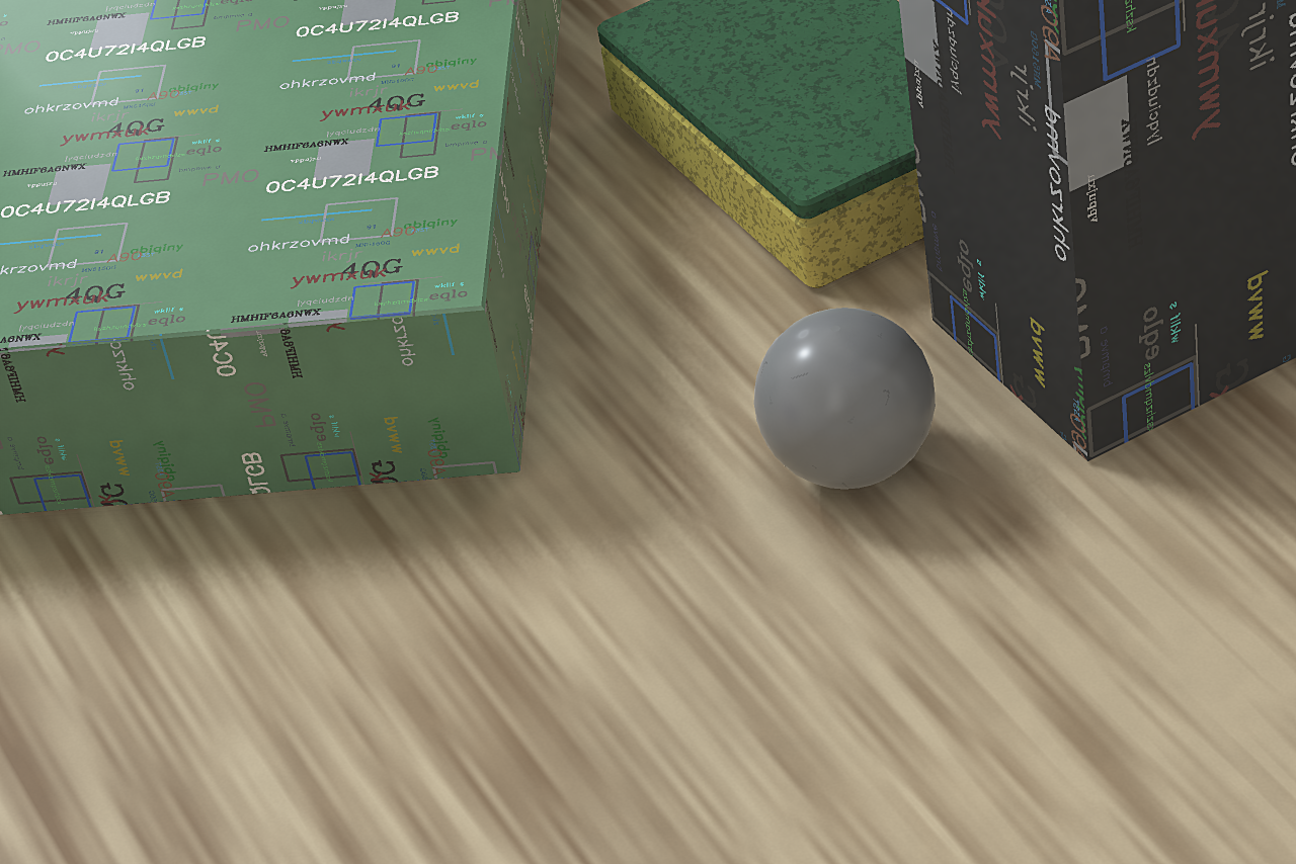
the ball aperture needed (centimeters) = 4
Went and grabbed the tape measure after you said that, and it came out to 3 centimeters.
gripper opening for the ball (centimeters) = 3
